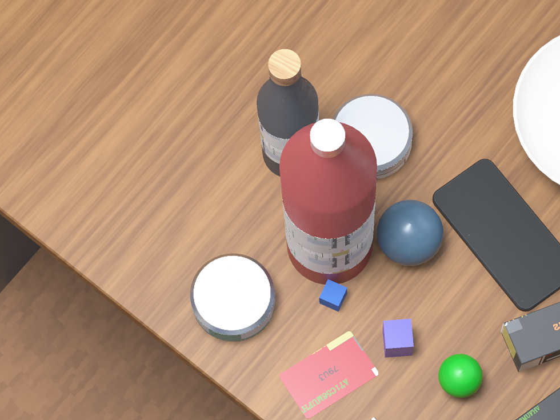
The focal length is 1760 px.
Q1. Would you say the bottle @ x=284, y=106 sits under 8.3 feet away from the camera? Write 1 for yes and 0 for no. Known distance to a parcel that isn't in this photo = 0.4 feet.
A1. 1

